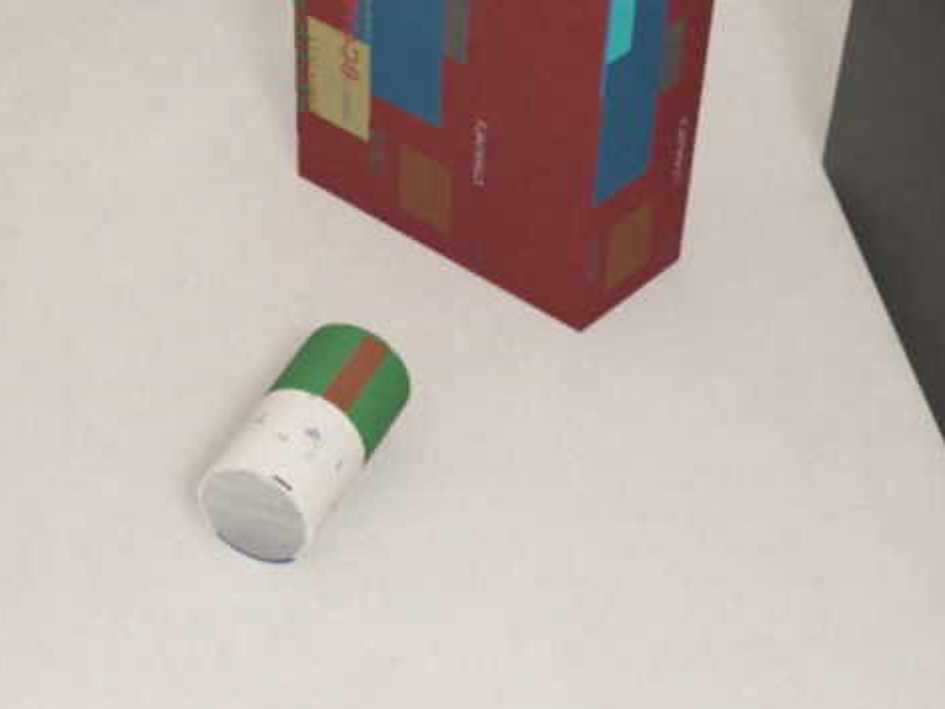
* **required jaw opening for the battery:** 25 mm.
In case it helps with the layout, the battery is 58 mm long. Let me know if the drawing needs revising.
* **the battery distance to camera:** 432 mm.
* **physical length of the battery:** 58 mm.
